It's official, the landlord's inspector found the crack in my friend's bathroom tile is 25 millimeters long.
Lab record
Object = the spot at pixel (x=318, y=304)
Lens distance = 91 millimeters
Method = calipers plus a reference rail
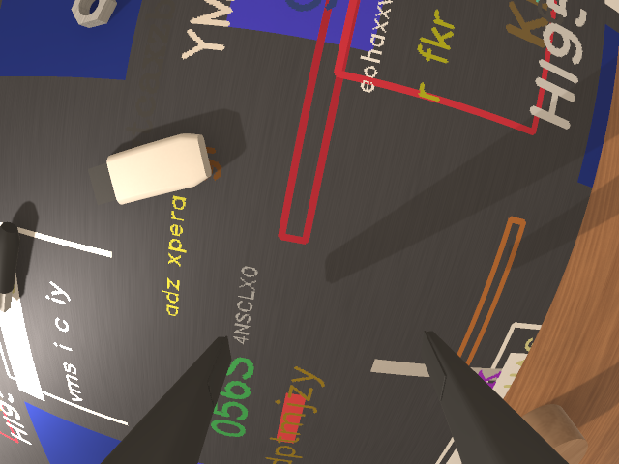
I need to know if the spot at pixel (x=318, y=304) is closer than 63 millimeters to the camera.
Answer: Nope
